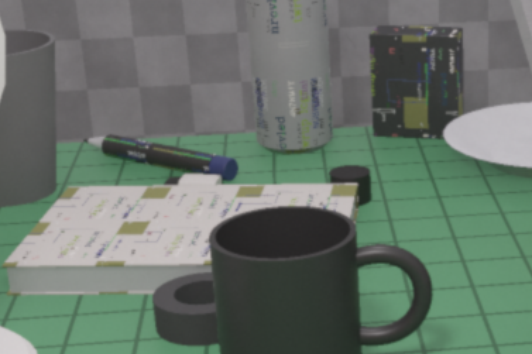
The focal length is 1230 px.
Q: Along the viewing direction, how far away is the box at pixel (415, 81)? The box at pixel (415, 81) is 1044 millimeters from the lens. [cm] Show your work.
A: Depth = 104.4 cm (given)
There's nothing to calculate: the depth is 104.4 cm.
